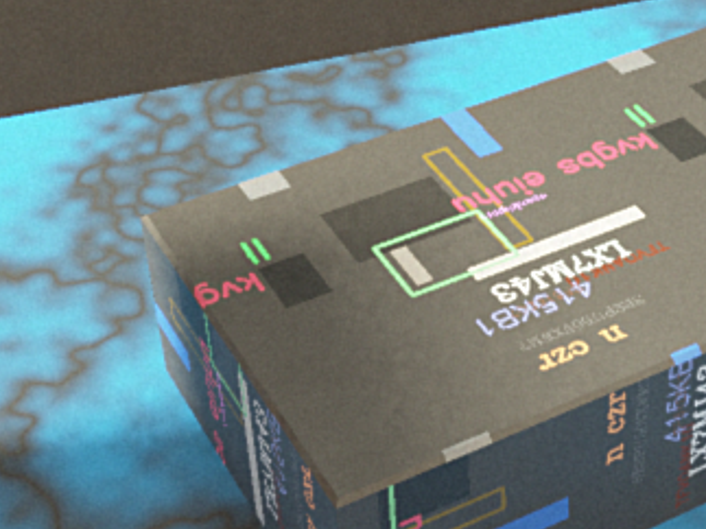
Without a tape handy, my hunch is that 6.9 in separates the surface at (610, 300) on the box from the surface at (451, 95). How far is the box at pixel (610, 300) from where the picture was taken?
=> Around 9.6 in
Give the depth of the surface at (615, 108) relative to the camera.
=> Around 11 in
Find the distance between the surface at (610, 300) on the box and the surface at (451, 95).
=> Around 4.2 in
